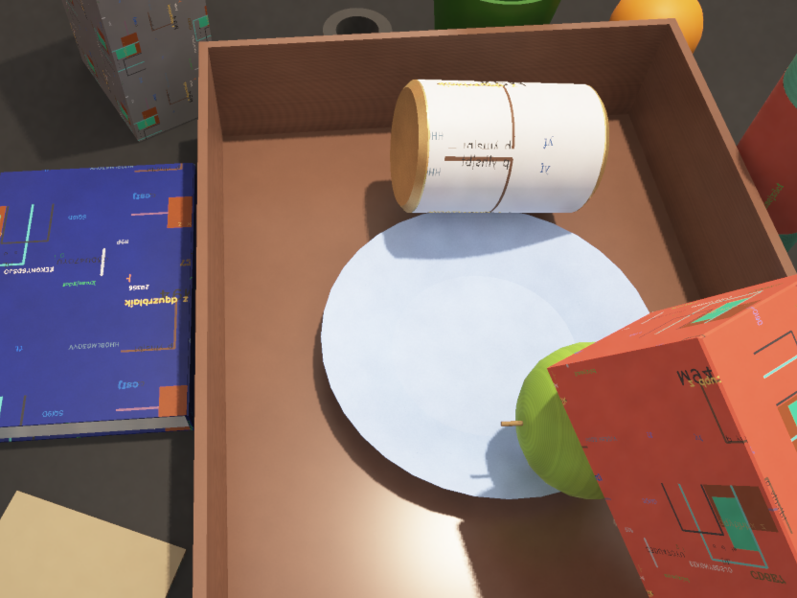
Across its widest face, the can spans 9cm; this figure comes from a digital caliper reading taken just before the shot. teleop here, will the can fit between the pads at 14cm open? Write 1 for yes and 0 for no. 1
